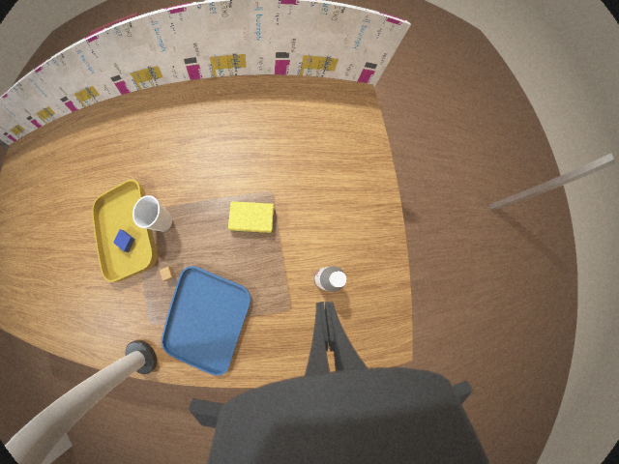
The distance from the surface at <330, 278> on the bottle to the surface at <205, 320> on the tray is 30 cm.
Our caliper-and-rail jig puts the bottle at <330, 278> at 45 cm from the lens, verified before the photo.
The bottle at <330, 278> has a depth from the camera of 45 cm.
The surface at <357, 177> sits 64 cm from the camera.
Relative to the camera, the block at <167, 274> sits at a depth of 48 cm.
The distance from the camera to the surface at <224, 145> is 59 cm.
